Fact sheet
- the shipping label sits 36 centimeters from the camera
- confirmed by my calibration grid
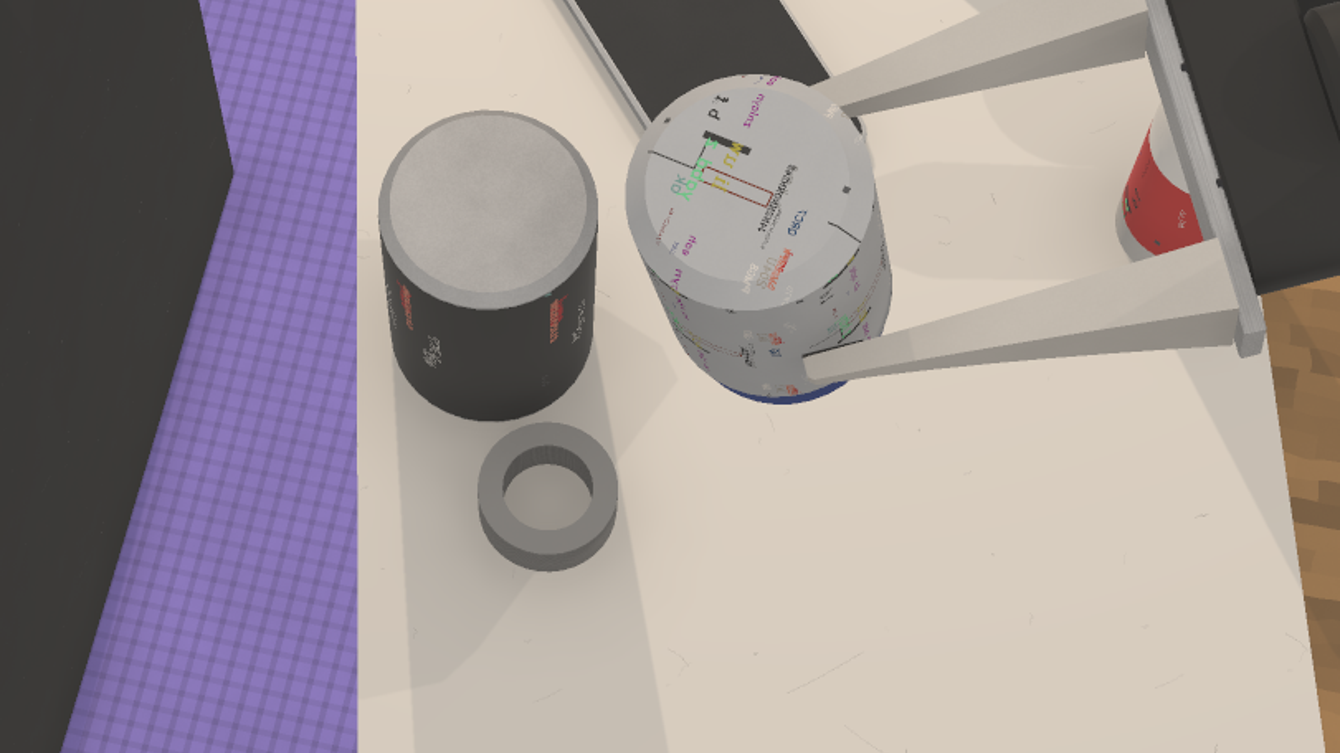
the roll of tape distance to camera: 106.7 centimeters
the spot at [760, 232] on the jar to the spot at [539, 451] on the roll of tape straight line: 31.6 centimeters
